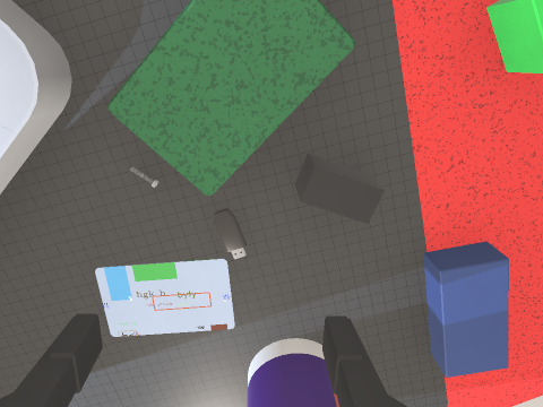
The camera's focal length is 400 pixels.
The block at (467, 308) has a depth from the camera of 24.1 cm.
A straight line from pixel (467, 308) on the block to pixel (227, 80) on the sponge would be 19.1 cm long.
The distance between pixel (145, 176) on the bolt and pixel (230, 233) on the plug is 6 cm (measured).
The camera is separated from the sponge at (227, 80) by 18.2 cm.
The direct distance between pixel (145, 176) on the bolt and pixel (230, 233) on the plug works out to 6 cm.
